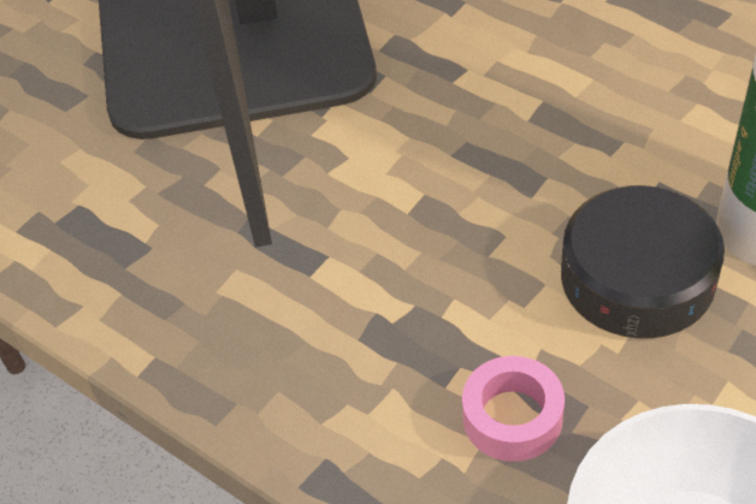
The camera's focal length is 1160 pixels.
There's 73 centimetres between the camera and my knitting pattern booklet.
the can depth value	60 centimetres
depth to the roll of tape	59 centimetres
